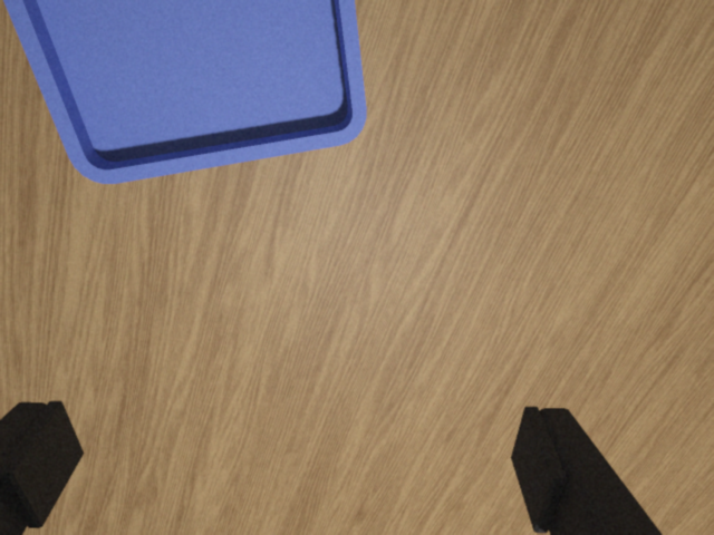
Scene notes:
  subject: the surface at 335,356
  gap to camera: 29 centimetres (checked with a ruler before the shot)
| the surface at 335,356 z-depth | 29 centimetres. |
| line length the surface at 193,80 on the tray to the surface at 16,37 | 6.7 centimetres. |
